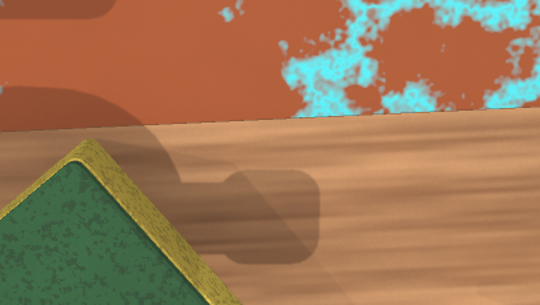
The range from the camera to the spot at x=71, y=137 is 23.2 cm.
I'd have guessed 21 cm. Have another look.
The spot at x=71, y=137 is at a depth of 23.2 cm.
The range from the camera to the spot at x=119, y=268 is 20.3 cm.
